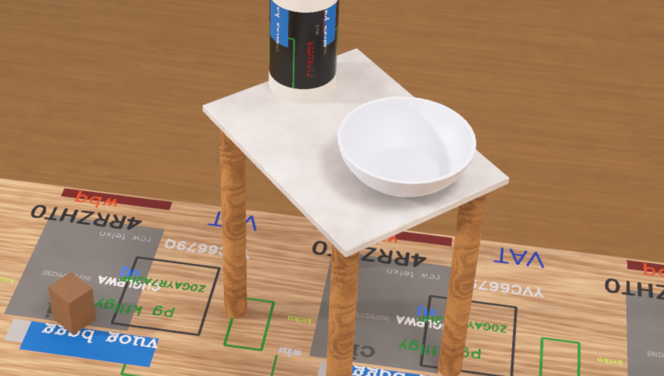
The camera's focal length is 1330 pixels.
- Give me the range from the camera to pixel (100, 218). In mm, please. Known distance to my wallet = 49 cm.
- Measured from the camera, pixel (100, 218) is 1381 millimetres away.
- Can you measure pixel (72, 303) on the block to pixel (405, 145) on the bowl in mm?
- The segment joining pixel (72, 303) on the block and pixel (405, 145) on the bowl has a length of 360 millimetres.
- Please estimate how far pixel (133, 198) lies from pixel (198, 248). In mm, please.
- The Euclidean distance from pixel (133, 198) to pixel (198, 248) measures 105 millimetres.
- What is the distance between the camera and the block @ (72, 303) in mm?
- Along the camera's viewing axis, the block @ (72, 303) is 1233 millimetres out.
